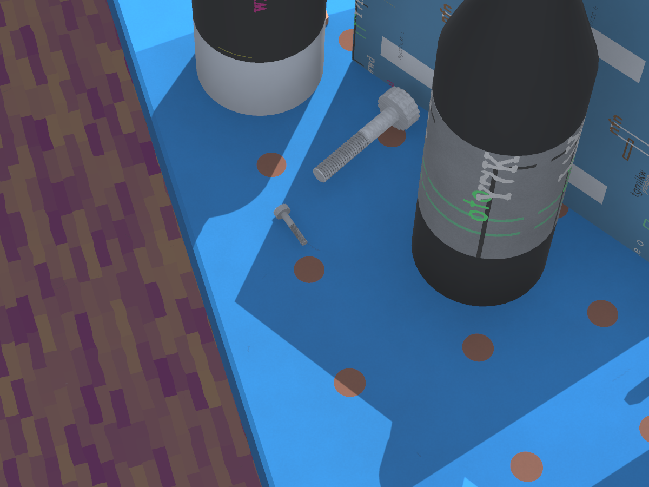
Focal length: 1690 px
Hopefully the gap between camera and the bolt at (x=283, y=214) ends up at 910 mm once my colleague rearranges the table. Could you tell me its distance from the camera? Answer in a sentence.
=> In camera coordinates, the bolt at (x=283, y=214) has a depth of 745 mm.
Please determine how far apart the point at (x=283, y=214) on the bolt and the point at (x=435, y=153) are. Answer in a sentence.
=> A string stretched from the point at (x=283, y=214) on the bolt to the point at (x=435, y=153) would measure 107 mm.
